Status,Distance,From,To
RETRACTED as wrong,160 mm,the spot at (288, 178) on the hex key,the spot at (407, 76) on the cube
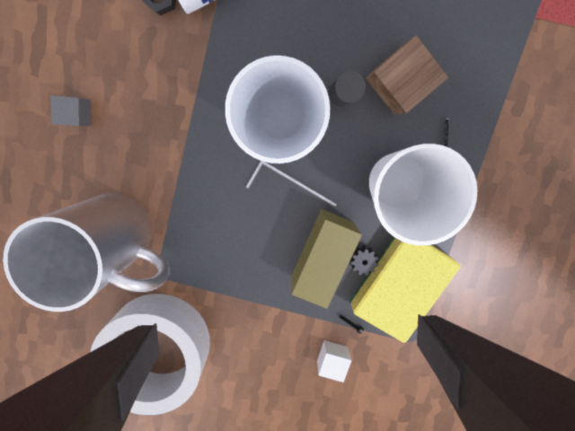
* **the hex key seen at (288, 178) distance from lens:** 408 mm.
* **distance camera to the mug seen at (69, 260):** 387 mm.
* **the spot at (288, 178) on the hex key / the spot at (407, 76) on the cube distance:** 136 mm.
